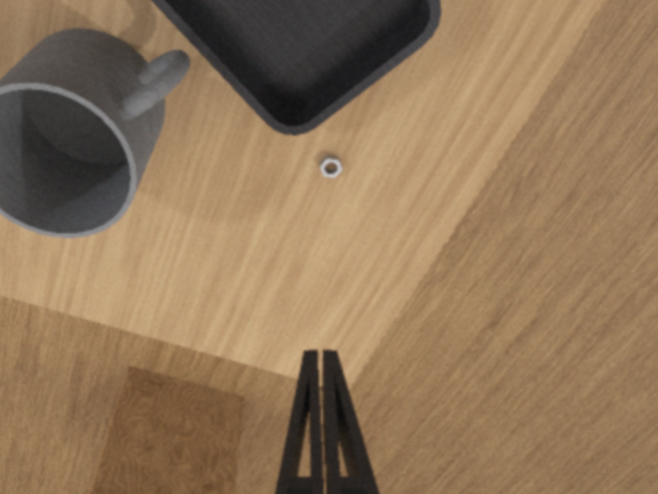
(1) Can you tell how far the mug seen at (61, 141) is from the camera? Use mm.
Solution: The camera is separated from the mug seen at (61, 141) by 391 millimetres.
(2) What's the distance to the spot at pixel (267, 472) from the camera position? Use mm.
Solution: In camera coordinates, the spot at pixel (267, 472) has a depth of 1923 millimetres.
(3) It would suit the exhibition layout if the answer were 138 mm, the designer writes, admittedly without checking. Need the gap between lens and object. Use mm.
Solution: The camera is separated from the spot at pixel (267, 472) by 1923 millimetres.
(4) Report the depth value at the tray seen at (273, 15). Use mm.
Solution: The range from the camera to the tray seen at (273, 15) is 353 millimetres.
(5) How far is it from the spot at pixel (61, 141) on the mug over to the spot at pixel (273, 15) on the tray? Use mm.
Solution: The distance from the spot at pixel (61, 141) on the mug to the spot at pixel (273, 15) on the tray is 158 millimetres.
